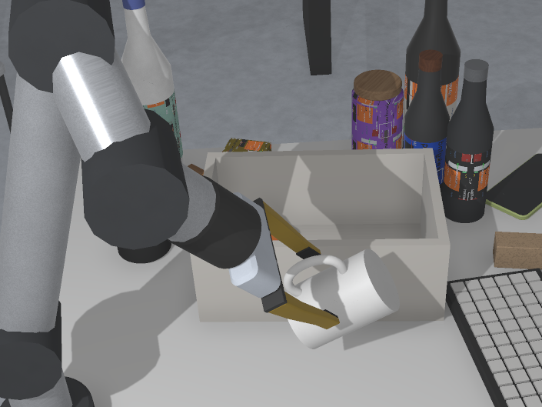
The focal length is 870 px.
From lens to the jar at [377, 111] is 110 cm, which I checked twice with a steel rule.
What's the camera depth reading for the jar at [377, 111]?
The depth is 110 cm.
